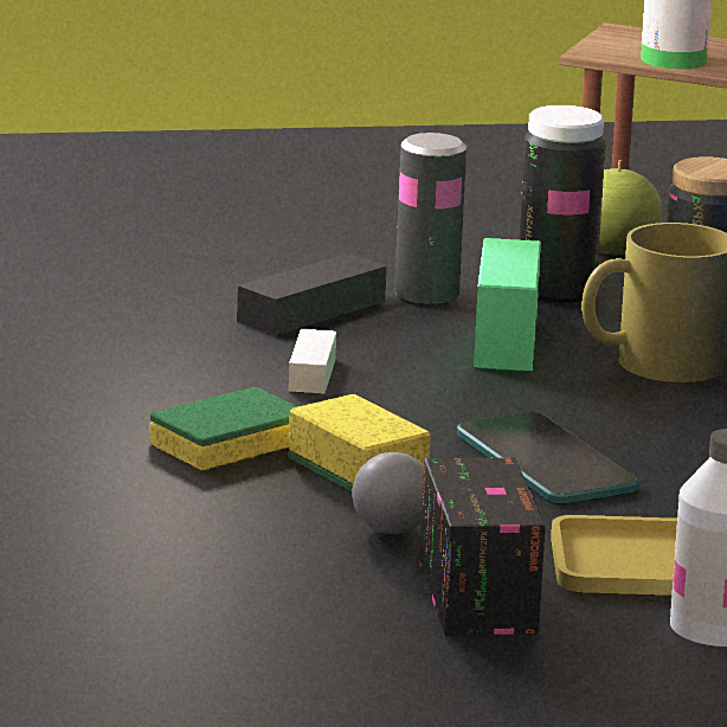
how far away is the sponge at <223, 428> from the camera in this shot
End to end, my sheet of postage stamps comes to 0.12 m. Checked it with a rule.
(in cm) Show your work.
Actual span: about 10.0 cm
Edges: (155, 446), (289, 413)
Span in pixels = sqrt((289 - 155)^2 + (446 - 413)^2) = 138 px
Focal length: about 3730 px
Depth = focal length * actual span / span in pixels = 3730 * 10.0 / 138 = 270.3 cm
